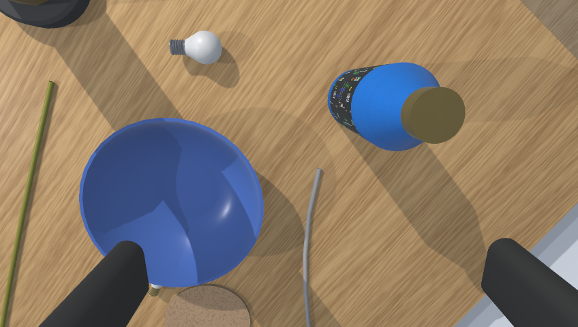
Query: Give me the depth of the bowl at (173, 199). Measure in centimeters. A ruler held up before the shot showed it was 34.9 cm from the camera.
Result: 34.9 cm
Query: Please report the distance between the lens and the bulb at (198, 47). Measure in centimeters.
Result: 28.9 cm
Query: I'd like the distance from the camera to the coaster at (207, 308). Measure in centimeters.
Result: 38.4 cm
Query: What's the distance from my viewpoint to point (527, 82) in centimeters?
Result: 34.2 cm
